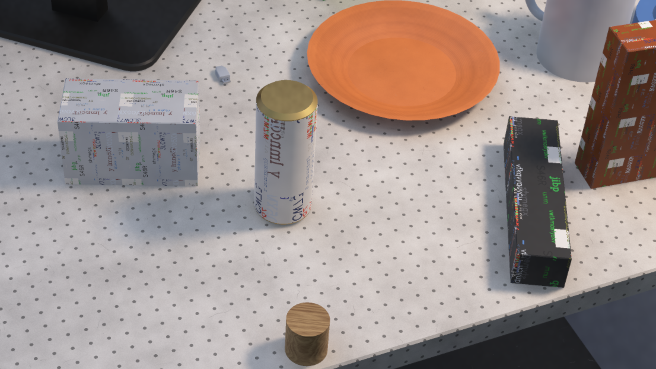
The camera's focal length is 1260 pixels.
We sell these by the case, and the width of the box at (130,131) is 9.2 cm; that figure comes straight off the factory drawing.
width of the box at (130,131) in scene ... 9.2 cm.
